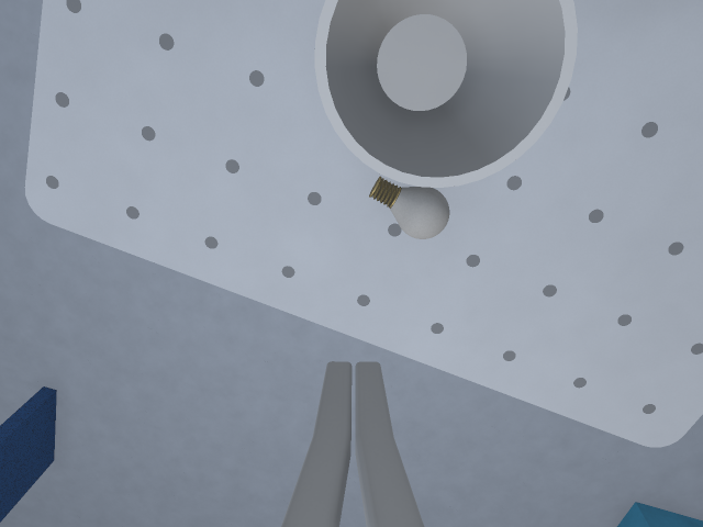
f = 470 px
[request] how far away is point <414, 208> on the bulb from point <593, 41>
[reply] 10.8cm
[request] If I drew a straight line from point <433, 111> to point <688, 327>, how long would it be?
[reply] 18.5cm
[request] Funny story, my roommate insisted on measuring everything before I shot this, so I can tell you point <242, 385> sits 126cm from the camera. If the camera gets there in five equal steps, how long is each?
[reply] 25.2cm
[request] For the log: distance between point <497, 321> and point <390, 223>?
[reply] 8.4cm
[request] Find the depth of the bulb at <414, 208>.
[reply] 22.1cm
